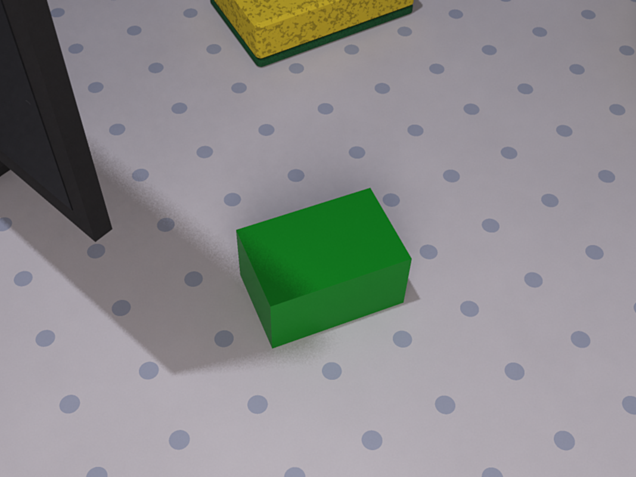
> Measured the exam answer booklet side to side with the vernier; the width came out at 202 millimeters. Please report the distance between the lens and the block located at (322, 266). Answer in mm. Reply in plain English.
Roughly 388 millimeters.
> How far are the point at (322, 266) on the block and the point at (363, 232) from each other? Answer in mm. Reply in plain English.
approx 28 millimeters
